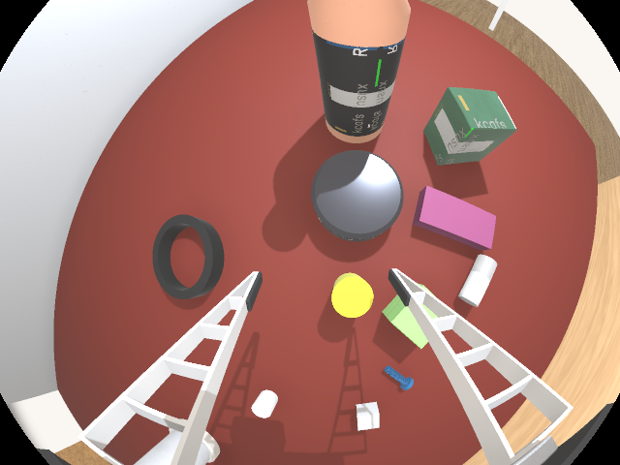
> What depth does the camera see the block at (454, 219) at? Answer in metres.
0.182
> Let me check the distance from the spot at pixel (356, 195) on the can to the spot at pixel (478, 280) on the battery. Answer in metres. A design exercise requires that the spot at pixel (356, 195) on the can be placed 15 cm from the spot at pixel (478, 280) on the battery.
0.152
